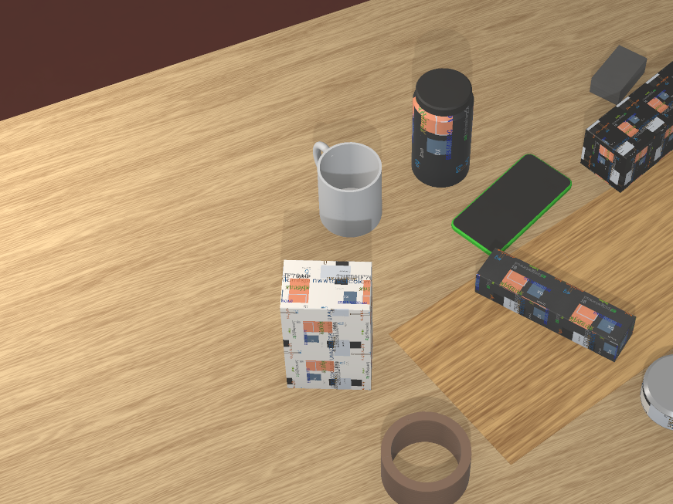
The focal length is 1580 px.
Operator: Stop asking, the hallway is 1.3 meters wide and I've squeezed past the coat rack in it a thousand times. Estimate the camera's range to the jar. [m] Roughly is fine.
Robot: About 1.9 meters.
